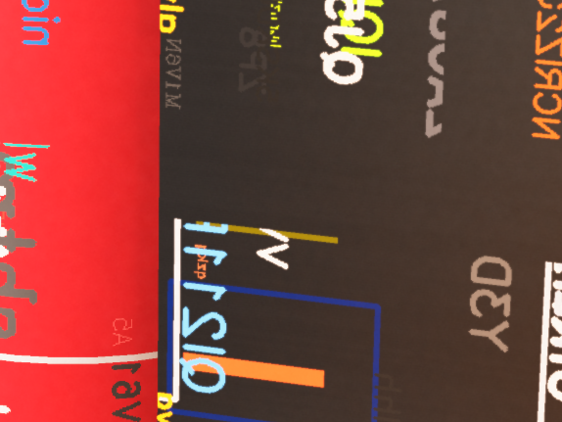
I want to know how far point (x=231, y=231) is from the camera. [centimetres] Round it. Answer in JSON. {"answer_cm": 44}
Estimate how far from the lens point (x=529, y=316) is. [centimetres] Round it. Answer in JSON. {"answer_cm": 43}
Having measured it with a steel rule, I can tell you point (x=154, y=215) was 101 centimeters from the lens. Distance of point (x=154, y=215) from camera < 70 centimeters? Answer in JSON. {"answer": false}
